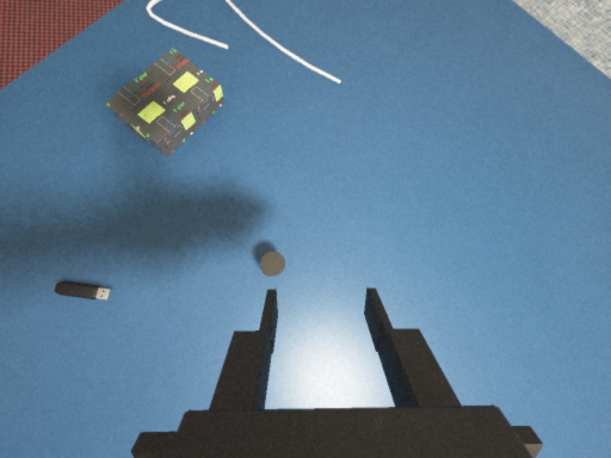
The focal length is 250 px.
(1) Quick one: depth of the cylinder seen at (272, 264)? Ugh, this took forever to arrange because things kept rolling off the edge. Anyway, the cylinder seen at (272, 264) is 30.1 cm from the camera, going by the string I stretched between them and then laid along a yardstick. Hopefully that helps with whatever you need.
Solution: 30.1 cm
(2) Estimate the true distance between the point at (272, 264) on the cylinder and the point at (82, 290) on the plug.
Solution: 21.3 cm
